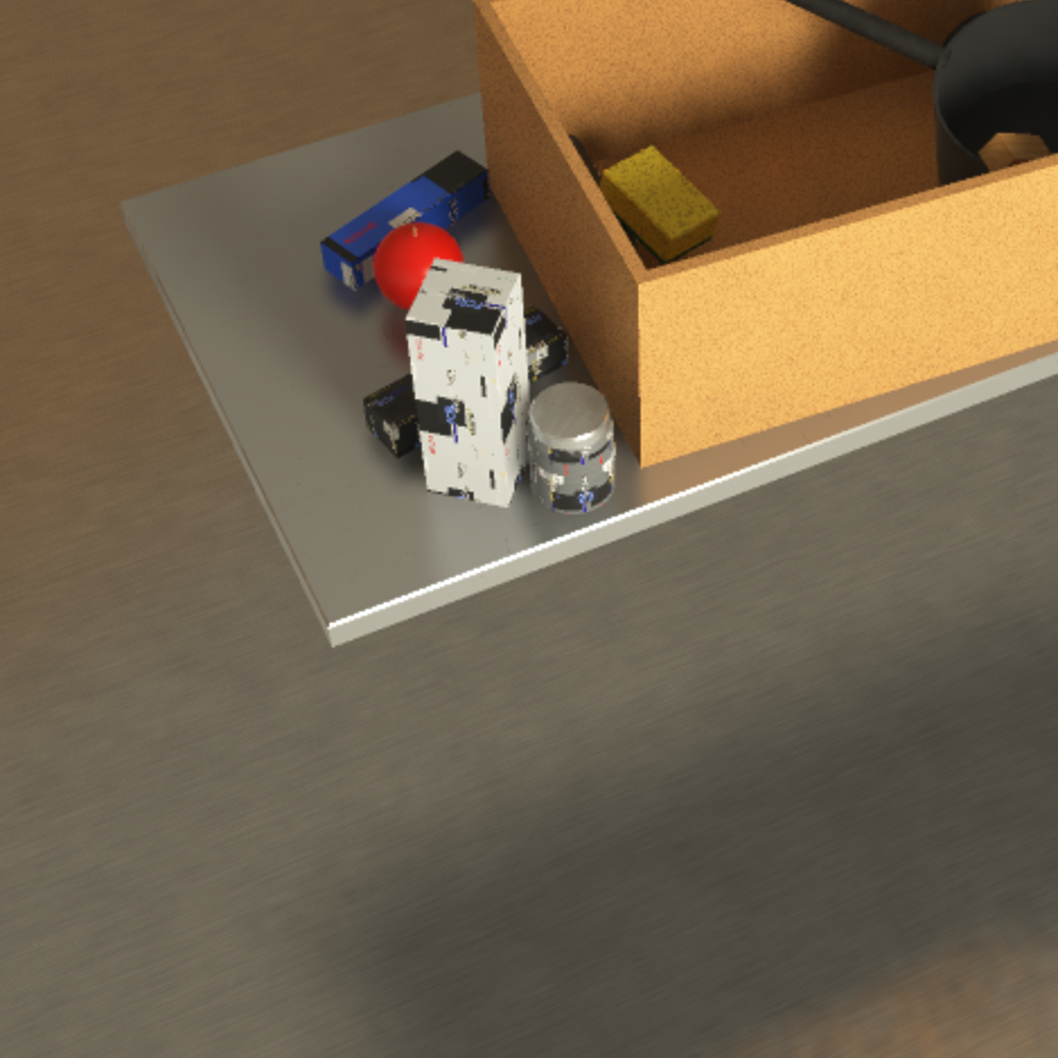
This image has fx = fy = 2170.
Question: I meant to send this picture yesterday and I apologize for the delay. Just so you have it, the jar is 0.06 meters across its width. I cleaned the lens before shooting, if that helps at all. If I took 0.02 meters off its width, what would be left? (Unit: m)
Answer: 0.04 meters

